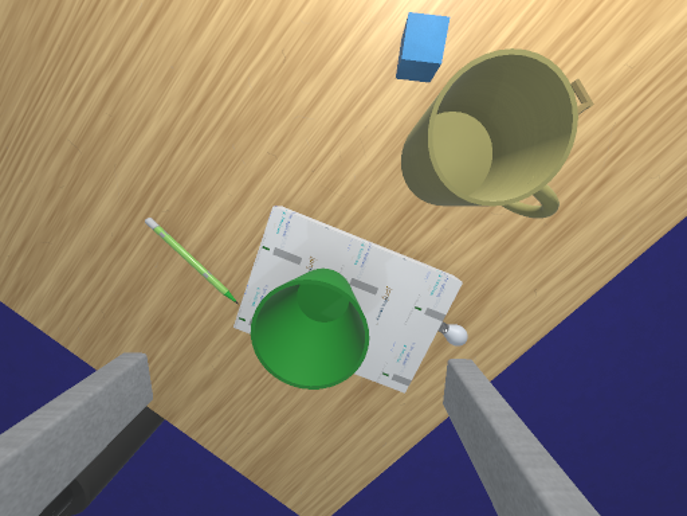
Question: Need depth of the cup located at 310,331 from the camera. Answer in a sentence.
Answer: The z-distance from the camera to the cup located at 310,331 is 242 millimeters.

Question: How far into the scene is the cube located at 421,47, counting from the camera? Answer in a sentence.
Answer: The cube located at 421,47 is at a depth of 204 millimeters.

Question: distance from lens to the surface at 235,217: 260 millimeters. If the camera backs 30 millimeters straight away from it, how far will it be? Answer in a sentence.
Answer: That comes to 290 millimeters.

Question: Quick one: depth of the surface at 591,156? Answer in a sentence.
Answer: Along the camera's viewing axis, the surface at 591,156 is 234 millimeters out.

